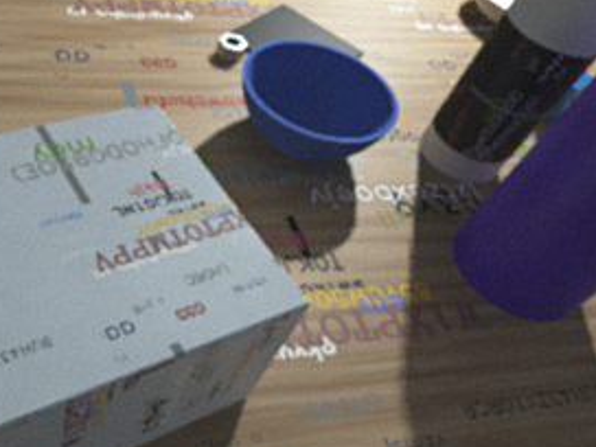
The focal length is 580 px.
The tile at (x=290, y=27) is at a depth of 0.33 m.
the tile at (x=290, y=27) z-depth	0.33 m
